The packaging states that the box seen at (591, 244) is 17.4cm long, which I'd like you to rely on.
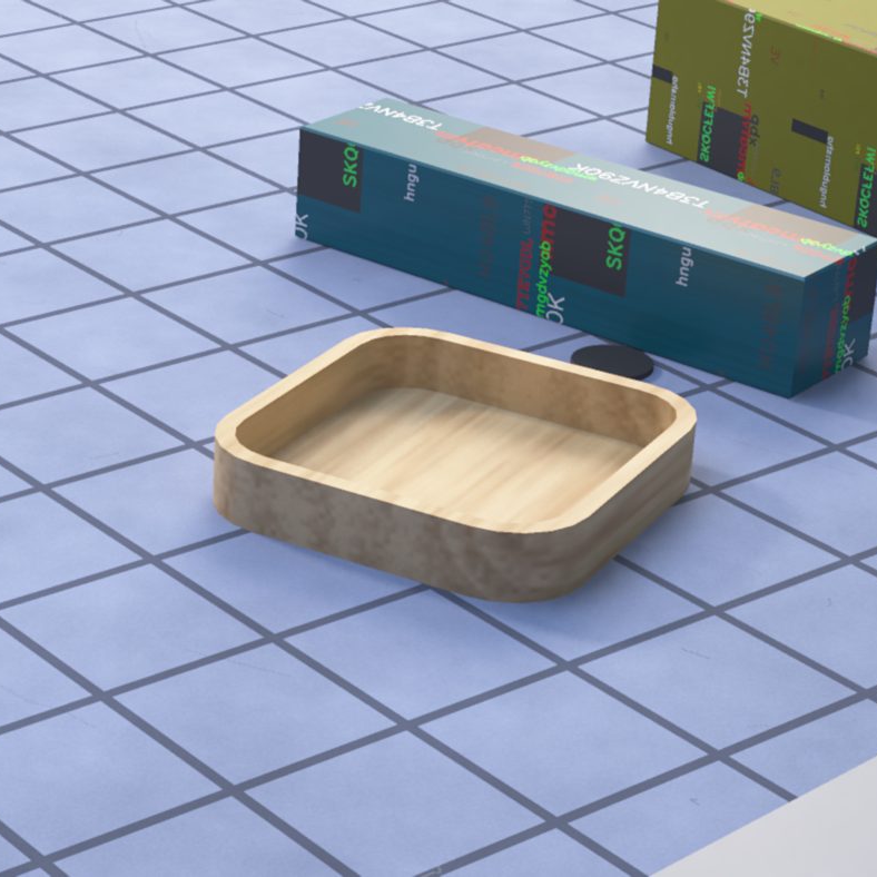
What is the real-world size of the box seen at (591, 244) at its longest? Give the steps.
Actual size = 17.4 cm (from the question)
No estimate is needed, so the answer is 17.4 cm.
